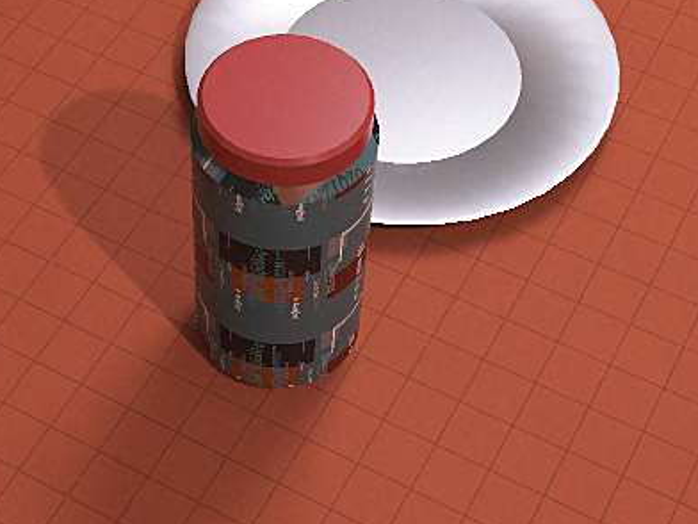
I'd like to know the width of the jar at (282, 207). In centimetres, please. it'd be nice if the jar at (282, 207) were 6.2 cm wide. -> 6.7 cm wide.
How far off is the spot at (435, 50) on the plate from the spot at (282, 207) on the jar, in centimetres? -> Roughly 24.3 cm.
